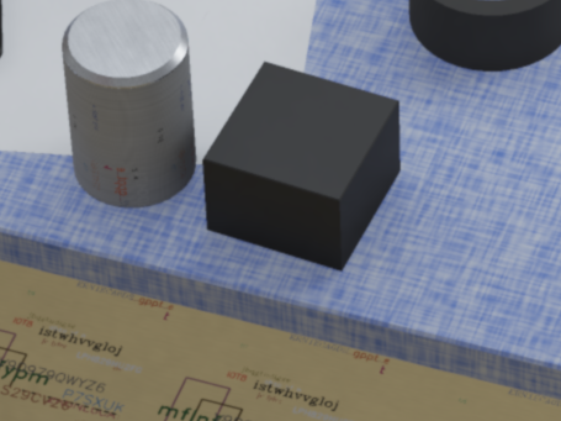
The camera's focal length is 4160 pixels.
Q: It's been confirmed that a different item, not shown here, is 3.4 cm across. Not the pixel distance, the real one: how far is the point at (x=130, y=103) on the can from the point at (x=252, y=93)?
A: 8 cm
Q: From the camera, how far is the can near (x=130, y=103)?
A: 241 cm
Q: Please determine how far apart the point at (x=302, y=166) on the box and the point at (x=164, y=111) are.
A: 9 cm
